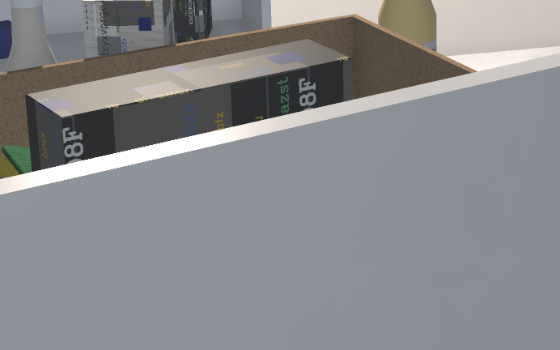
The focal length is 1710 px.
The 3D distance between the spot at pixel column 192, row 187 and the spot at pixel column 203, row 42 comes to 0.697 m.
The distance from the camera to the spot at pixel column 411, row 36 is 1.728 m.
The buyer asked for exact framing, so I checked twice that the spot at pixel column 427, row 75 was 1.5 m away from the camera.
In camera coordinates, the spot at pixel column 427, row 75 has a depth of 1.5 m.
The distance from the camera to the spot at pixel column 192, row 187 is 0.871 m.
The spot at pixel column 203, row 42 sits 1.545 m from the camera.
